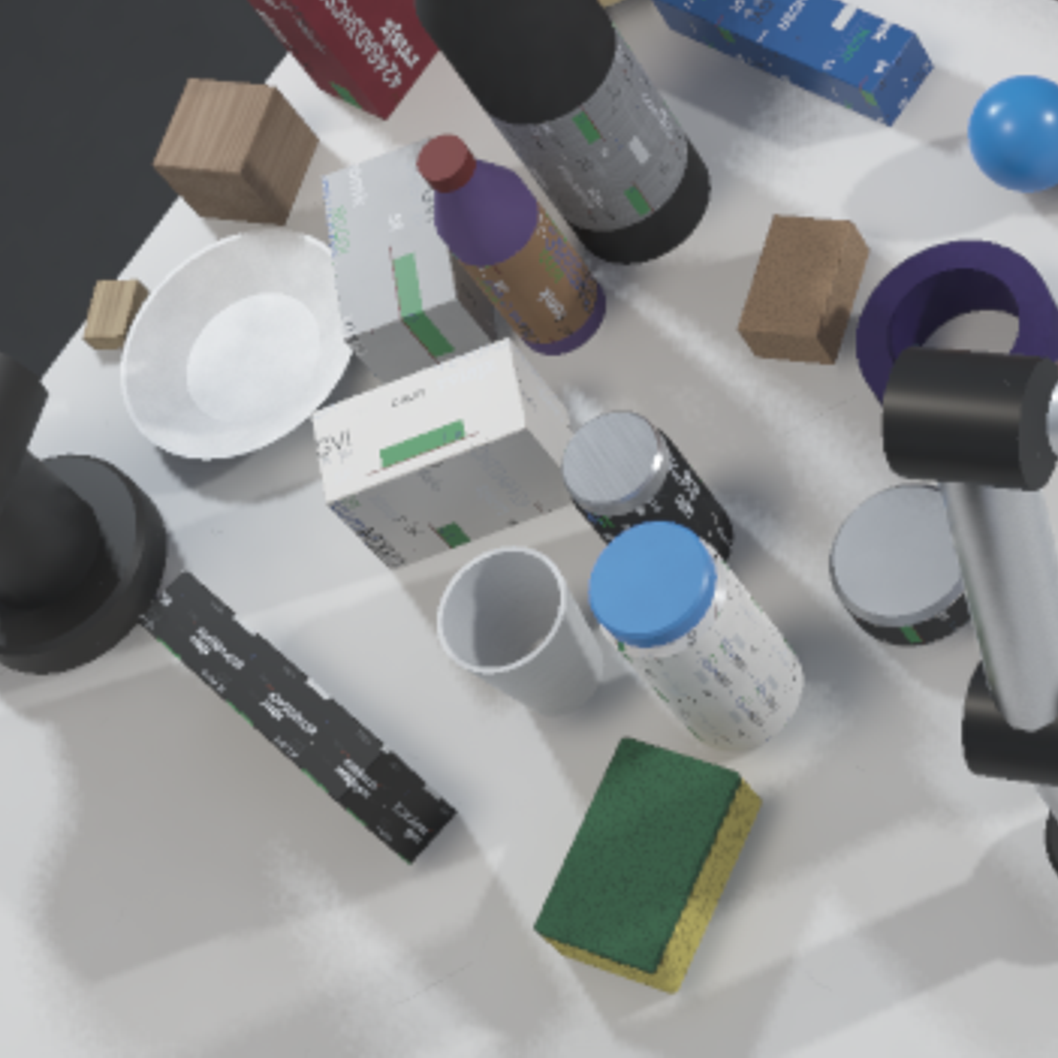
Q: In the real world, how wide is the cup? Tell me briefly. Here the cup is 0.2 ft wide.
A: 0.2 ft
